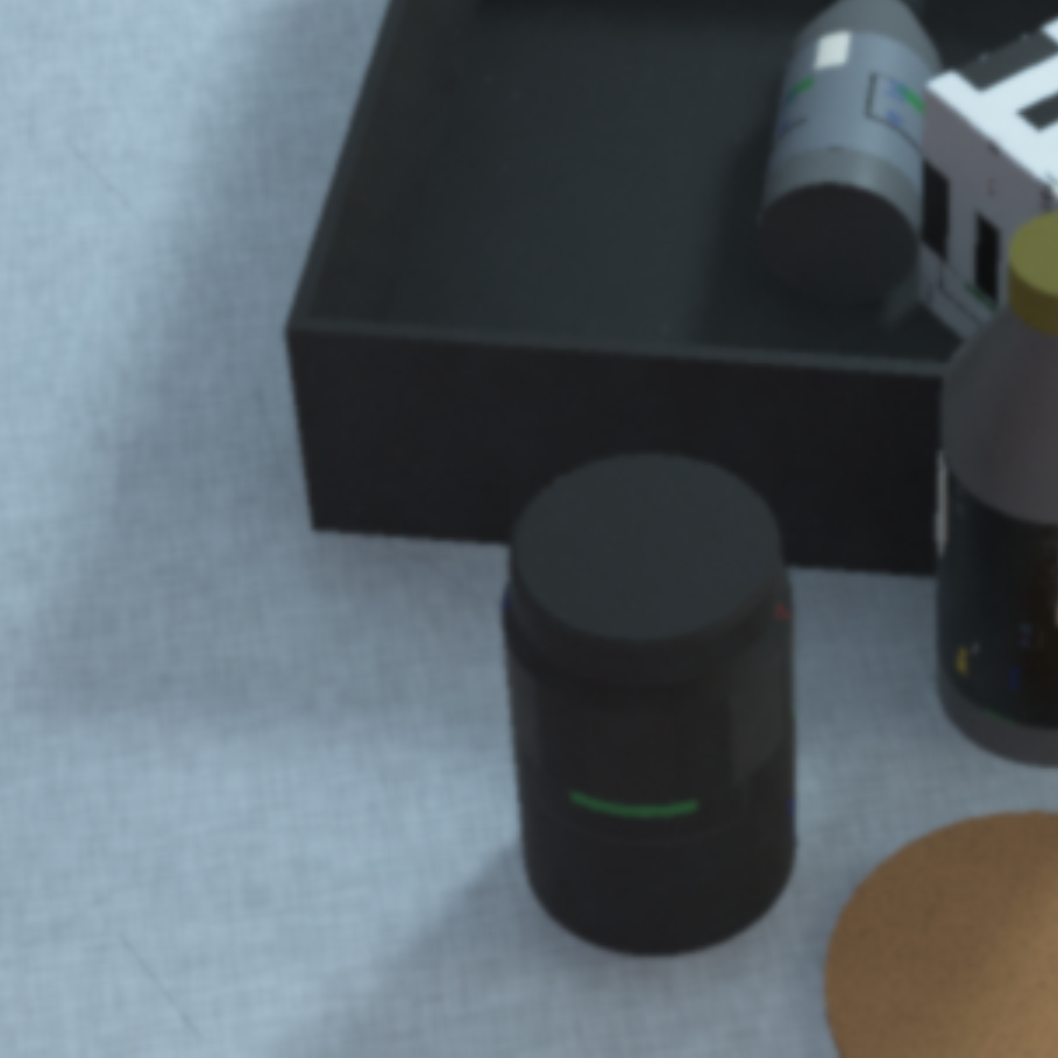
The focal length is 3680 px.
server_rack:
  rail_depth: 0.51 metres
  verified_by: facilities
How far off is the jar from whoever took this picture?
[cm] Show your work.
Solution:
Actual size ≈ 6.5 cm
Edges: (510, 713), (792, 697)
Size in the image = sqrt((792 - 510)^2 + (713 - 697)^2) = 282 px
Depth = focal length * actual size / size in the image = 3680 * 6.5 / 282 = 84.8 cm
